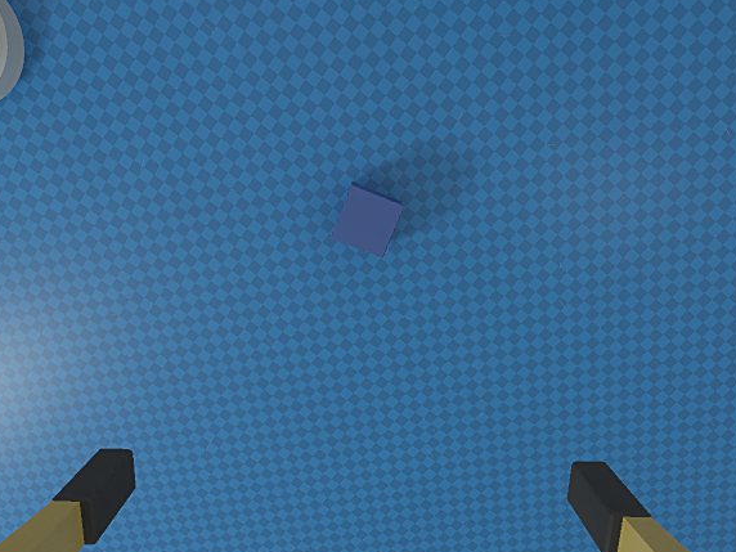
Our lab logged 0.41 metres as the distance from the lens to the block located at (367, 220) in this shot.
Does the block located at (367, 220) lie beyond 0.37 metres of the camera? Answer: Yes.
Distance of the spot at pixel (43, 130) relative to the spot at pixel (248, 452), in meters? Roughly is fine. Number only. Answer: 0.38
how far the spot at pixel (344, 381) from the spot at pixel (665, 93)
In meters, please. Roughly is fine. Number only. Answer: 0.4
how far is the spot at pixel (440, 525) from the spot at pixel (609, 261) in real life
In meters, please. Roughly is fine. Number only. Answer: 0.34
